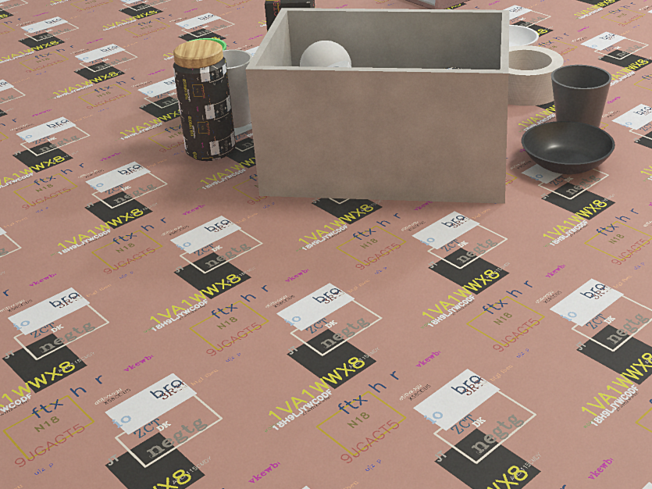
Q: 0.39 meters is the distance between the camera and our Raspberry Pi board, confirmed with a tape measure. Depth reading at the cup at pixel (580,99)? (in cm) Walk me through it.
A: True size ~ 7.0 cm
Opposite edges: (552, 89), (606, 98)
Size in pixels = sqrt((606 - 552)**2 + (98 - 89)**2) = 55 px
Focal length ~ 980 px
Depth = focal length * true size / size in pixels = 980 * 7.0 / 55 = 124.7 cm
